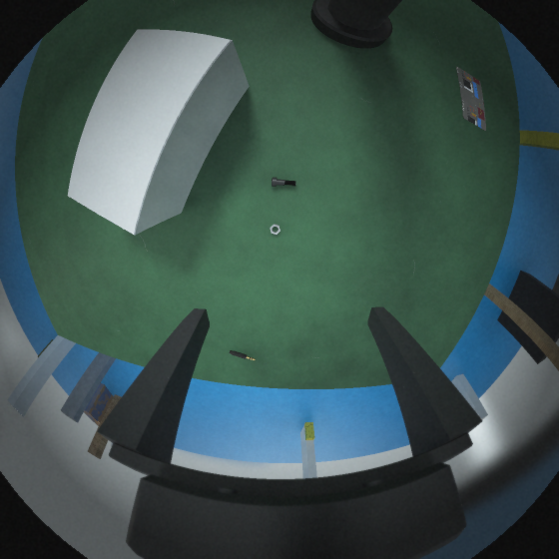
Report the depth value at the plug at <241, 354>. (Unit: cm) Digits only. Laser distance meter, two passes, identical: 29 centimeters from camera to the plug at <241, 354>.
29
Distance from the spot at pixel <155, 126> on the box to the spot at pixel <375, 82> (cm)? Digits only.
21.3
